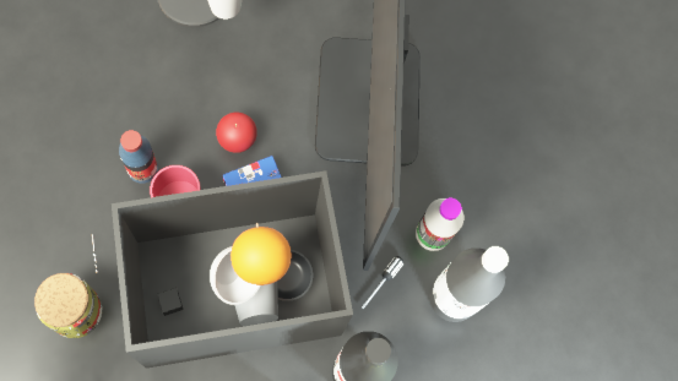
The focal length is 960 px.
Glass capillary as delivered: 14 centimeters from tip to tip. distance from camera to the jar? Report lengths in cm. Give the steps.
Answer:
Physical size ≈ 7.6 cm
Opposite edges: (48, 325), (88, 286)
Size in the image = √((88 − 48)² + (325 − 286)²) = 56 px
Distance from the camera = focal length × physical size / size in the image = 960 × 7.6 / 56 = 130.3 cm
